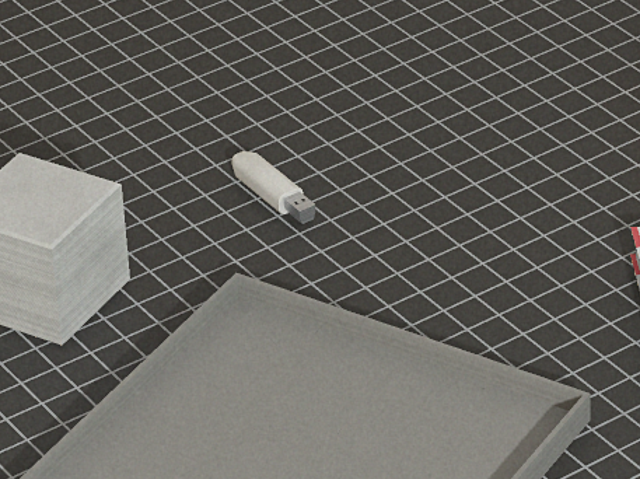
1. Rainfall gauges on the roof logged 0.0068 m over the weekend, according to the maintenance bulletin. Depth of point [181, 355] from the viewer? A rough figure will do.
1.3 m
